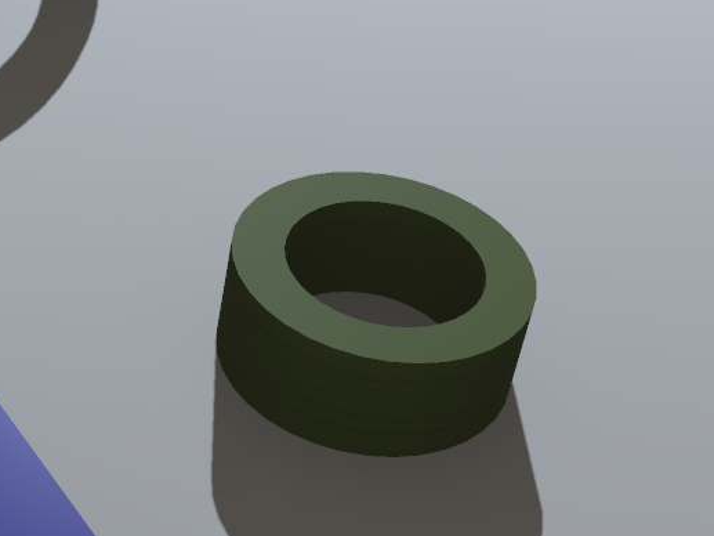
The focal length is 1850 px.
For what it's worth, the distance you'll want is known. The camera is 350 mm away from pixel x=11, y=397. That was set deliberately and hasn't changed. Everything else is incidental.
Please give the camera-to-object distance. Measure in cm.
The depth of pixel x=11, y=397 is 35 cm.

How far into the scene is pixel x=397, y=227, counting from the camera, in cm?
The z-distance from the camera to pixel x=397, y=227 is 38.2 cm.

